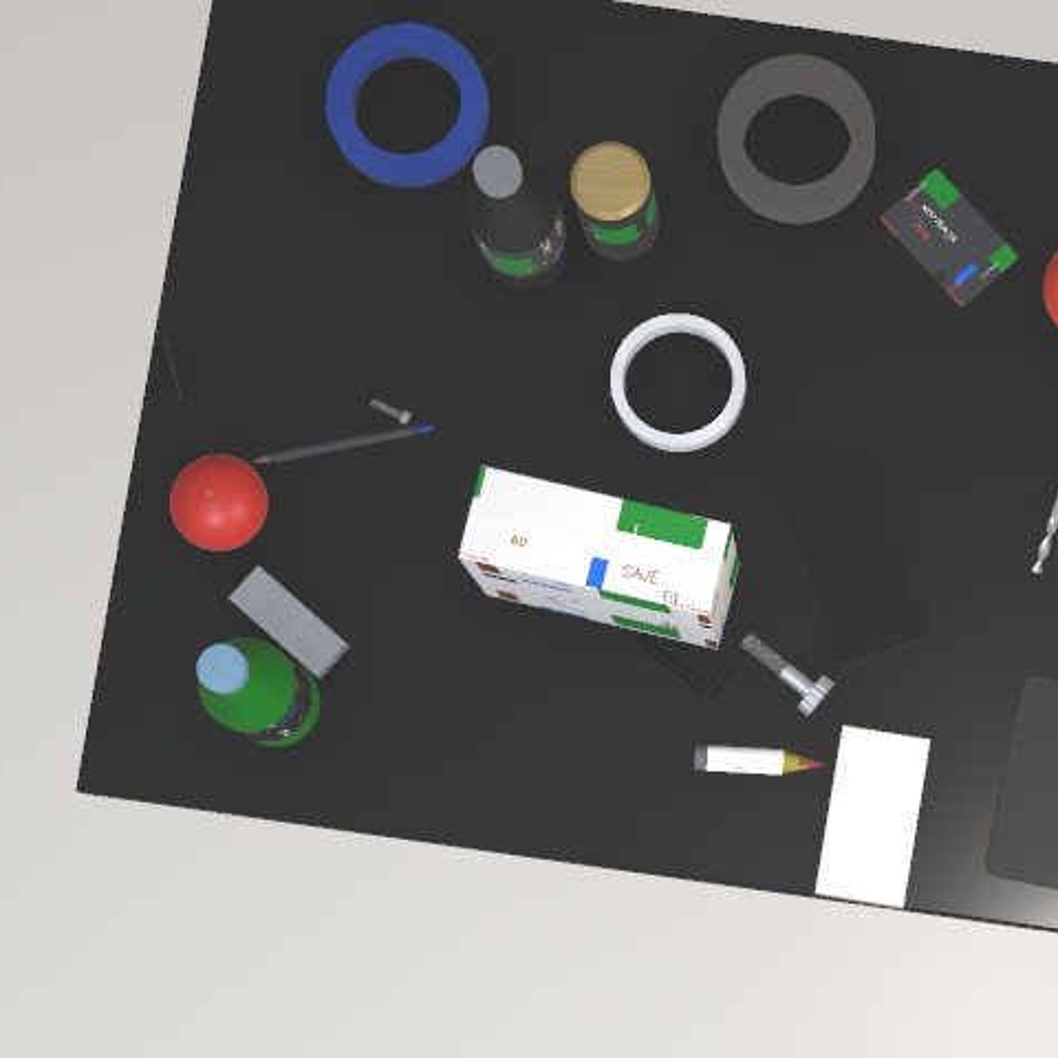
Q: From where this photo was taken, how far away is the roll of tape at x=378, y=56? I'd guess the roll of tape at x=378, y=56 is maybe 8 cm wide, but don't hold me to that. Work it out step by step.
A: True span ≈ 11.1 cm
Endpoints: (327, 105), (488, 105)
Span in the image = 488 − 327 = 161 px
Focal length ≈ 3730 px
Depth = focal length × true span / span in the image = 3730 × 11.1 / 161 = 257.2 cm
